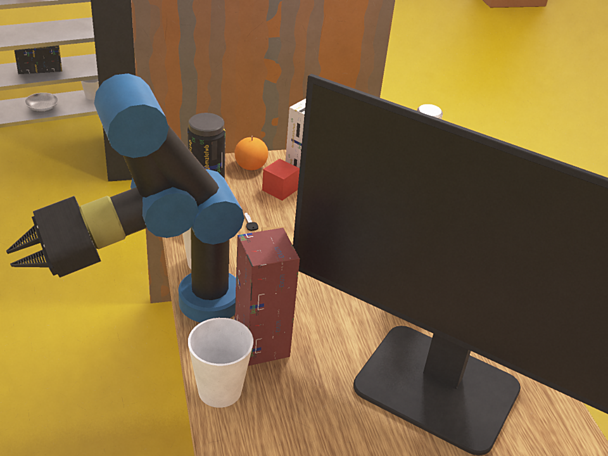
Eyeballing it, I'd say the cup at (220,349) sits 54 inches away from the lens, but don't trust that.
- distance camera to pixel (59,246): 41.2 inches.
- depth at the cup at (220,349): 44.7 inches.
